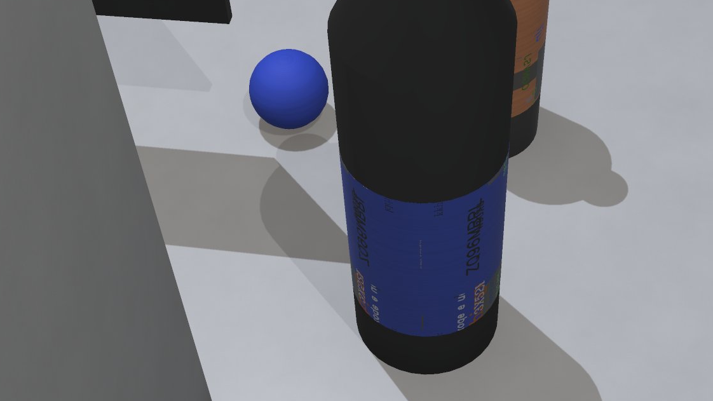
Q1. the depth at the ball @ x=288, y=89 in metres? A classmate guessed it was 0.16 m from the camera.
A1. 0.754 m

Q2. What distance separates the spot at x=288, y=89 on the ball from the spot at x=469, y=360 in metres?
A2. 0.23 m

